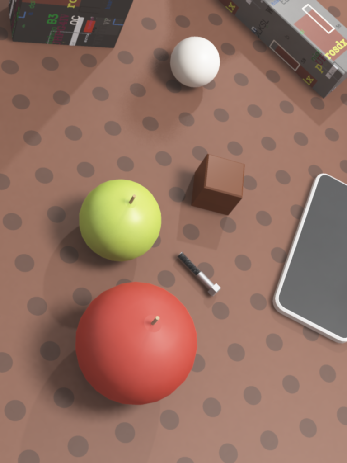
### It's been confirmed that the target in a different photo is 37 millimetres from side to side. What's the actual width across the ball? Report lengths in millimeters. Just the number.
42

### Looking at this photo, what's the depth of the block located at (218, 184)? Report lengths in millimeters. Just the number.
650

